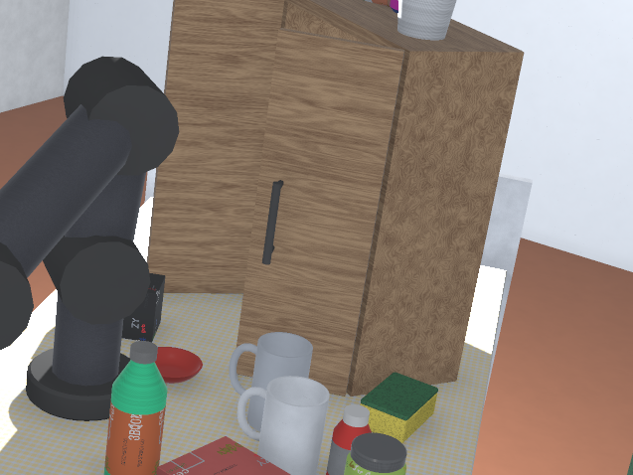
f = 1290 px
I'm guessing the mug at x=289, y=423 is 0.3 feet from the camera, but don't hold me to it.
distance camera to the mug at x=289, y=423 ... 4.9 feet
